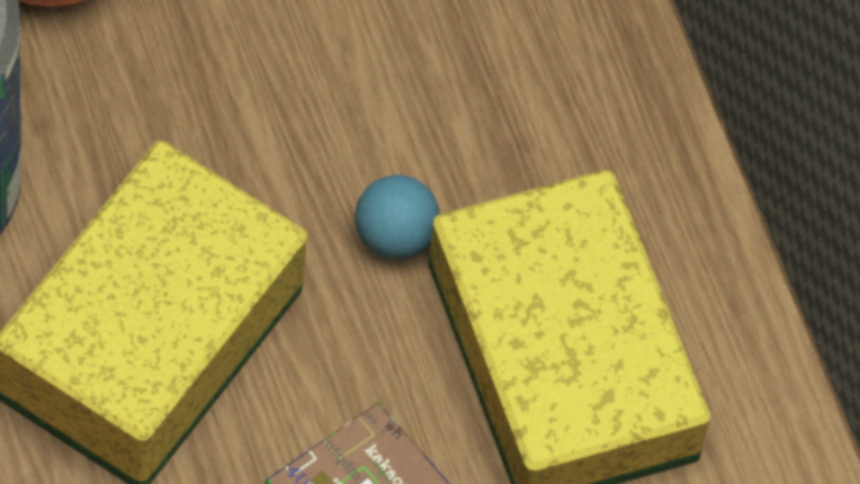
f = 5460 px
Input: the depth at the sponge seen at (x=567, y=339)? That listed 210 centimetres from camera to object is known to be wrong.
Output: The camera is 170 centimetres from the sponge seen at (x=567, y=339).
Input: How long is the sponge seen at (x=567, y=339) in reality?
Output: Estimated 10 centimetres.
